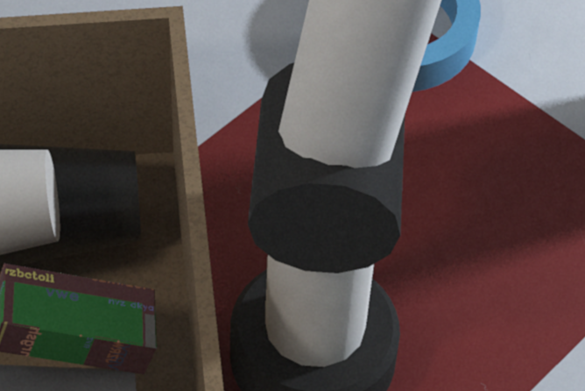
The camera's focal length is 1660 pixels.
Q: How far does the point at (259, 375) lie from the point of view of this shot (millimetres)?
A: about 867 mm
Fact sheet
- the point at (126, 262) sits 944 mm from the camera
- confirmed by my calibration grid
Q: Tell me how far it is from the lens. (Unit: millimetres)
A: 944 mm
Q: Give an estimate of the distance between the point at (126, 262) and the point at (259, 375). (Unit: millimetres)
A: about 122 mm
